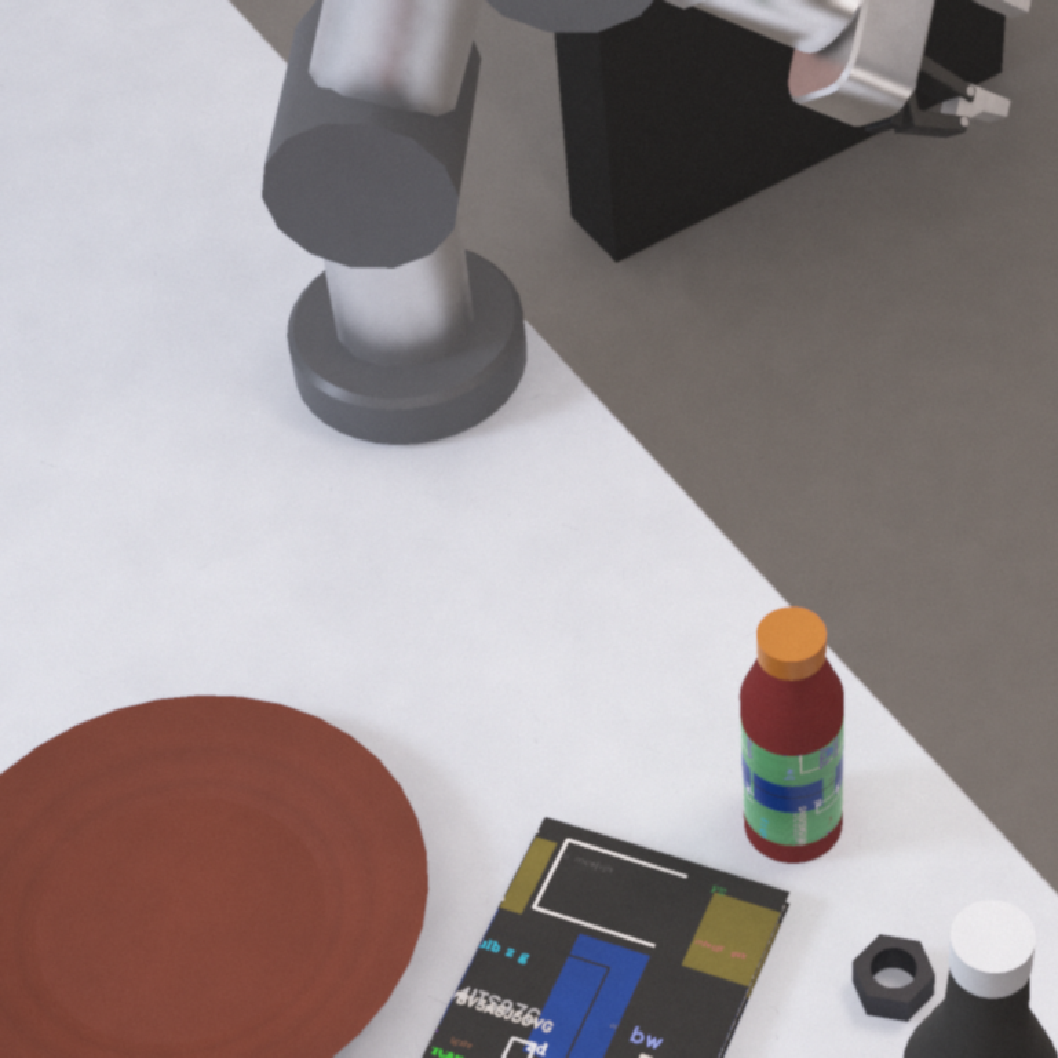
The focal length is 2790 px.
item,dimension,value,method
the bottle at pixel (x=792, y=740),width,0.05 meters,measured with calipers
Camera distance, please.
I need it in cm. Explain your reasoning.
True size ≈ 5.0 cm (as stated)
Edges: (740, 734), (843, 734)
Size in the image = 843 − 740 = 103 px
Depth = focal length × true size ÷ size in the image = 2790 × 5.0 ÷ 103 = 135.4 cm
